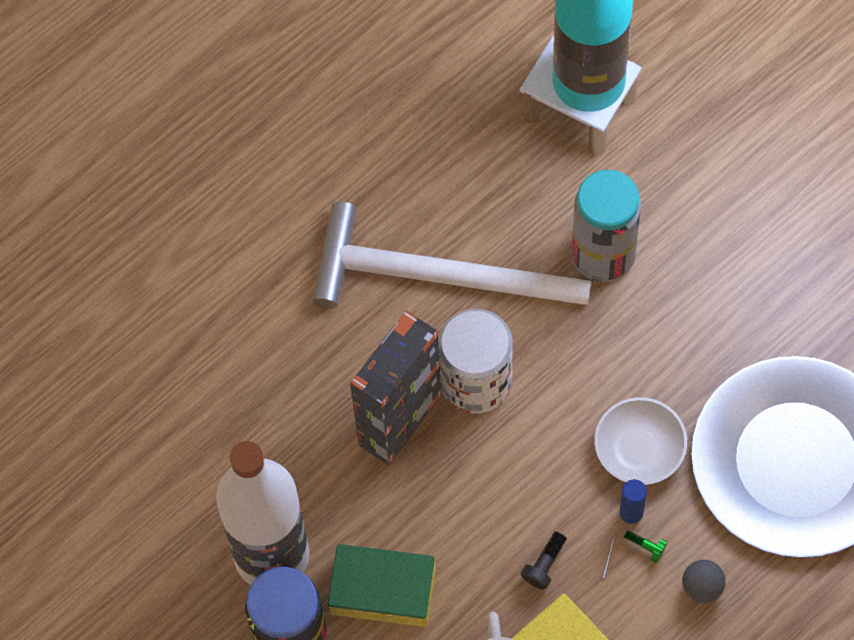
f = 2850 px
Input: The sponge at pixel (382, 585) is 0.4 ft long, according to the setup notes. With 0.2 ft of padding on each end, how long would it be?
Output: 0.8 ft
